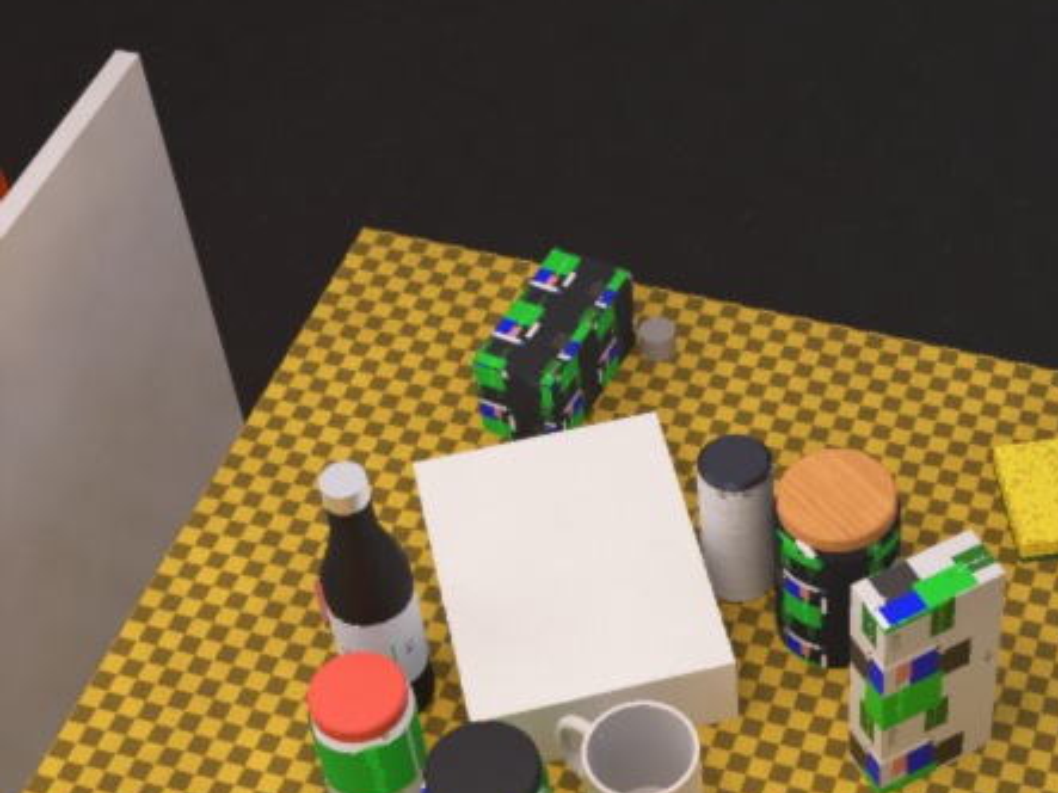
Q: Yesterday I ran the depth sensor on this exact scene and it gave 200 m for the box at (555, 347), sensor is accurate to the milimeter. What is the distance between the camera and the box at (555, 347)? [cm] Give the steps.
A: 200 m can't be right, so I'll go by the picture.
Actual span ≈ 9.9 cm
Endpoints: (506, 315), (606, 384)
Apparent span = √((606 - 506)² + (384 - 315)²) = 121 px
Focal length ≈ 2310 px
Depth = focal length · actual span / apparent span = 2310 · 9.9 / 121 = 189.0 cm
